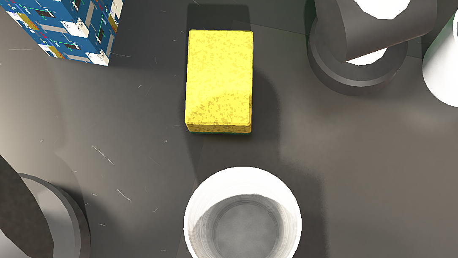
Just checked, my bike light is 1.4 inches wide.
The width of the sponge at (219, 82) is 2.4 inches.
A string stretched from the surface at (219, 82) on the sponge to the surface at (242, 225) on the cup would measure 5.4 inches.
